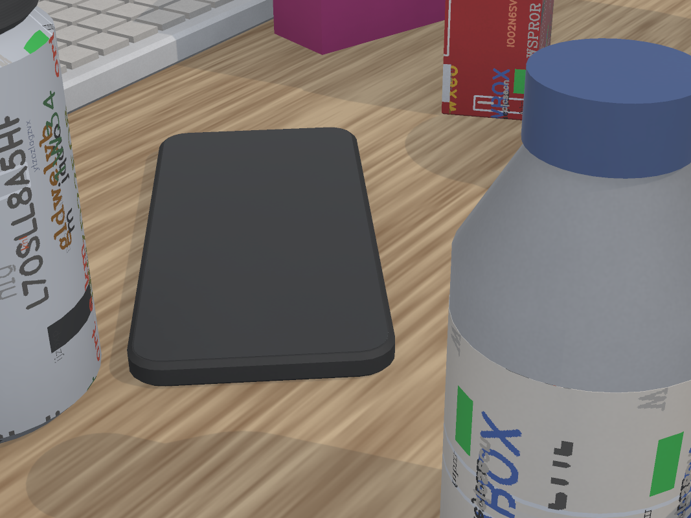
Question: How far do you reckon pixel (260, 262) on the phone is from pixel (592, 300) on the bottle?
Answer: 178mm.

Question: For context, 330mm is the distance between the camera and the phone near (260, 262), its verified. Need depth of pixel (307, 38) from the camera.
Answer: 501mm.

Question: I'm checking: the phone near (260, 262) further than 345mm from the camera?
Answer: Nope.

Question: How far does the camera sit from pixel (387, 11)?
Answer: 510mm.

